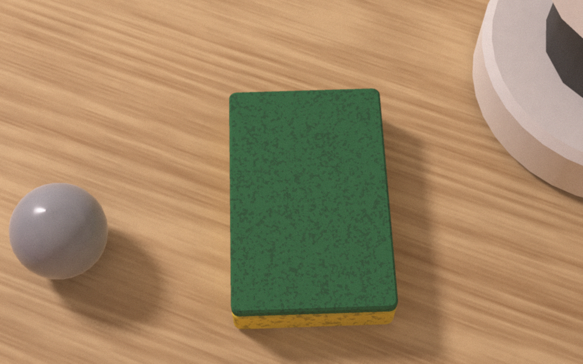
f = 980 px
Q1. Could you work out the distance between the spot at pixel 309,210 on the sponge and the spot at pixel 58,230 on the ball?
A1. 10.9 cm

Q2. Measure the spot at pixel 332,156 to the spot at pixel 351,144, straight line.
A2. 1.1 cm

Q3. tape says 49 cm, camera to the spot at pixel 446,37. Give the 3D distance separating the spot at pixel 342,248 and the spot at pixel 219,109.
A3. 10.2 cm

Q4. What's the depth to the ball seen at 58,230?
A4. 40 cm

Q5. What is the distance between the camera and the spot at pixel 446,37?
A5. 49 cm

